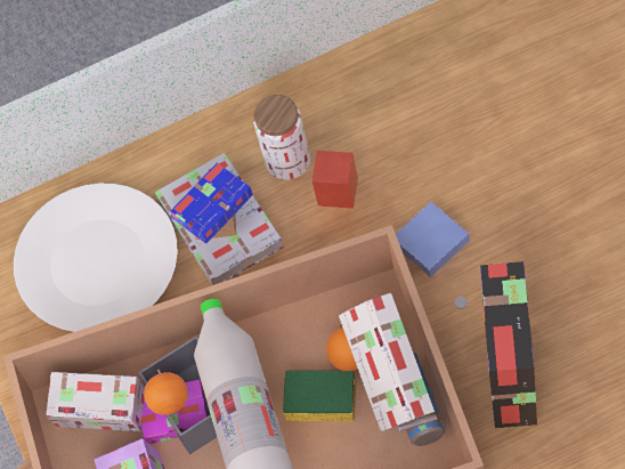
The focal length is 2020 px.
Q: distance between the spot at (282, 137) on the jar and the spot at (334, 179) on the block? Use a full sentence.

A string stretched from the spot at (282, 137) on the jar to the spot at (334, 179) on the block would measure 0.1 m.

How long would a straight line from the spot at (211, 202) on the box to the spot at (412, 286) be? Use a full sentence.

The spot at (211, 202) on the box and the spot at (412, 286) are 0.35 m apart.

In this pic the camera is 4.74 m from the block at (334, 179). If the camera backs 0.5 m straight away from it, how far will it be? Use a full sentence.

Going by the figure you gave, it's 5.24 m.

